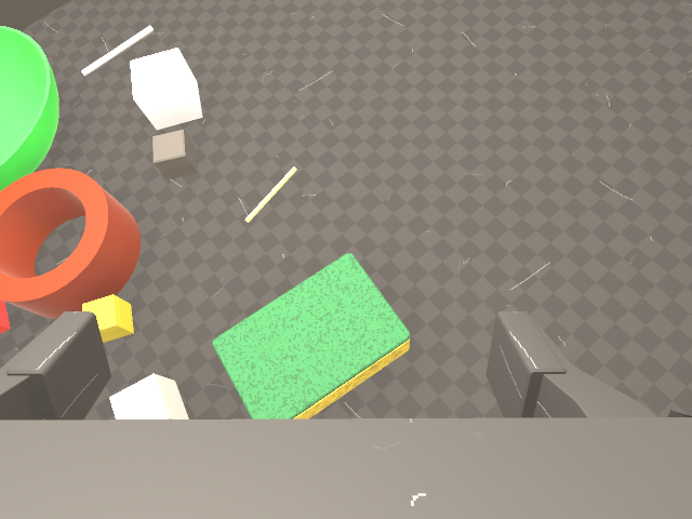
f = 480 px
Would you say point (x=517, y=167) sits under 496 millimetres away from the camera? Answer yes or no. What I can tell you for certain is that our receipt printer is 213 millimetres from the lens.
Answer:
Yes.
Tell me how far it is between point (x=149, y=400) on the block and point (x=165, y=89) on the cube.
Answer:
Around 255 millimetres, point to point.
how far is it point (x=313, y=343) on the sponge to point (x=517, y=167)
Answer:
Straight line: 221 millimetres.
